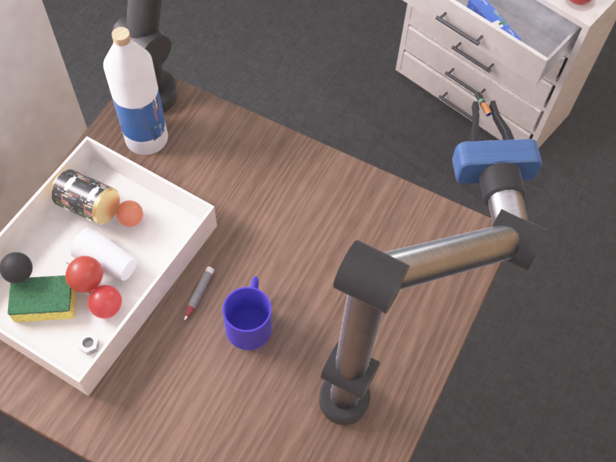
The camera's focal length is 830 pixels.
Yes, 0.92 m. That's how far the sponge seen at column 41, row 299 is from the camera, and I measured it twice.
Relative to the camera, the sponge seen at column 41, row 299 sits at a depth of 0.92 m.
